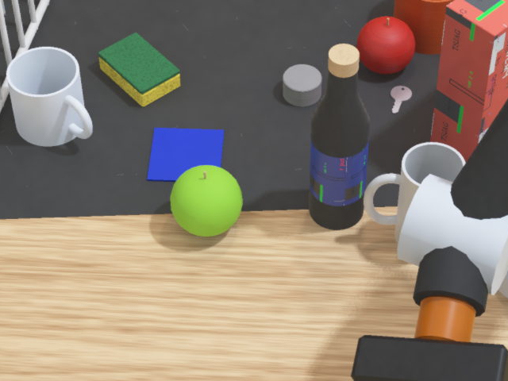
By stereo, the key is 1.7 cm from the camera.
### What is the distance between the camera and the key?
That 1.7 cm doesn't fit this picture. I'd estimate 1.68 m.

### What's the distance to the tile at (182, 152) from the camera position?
1.61 m.

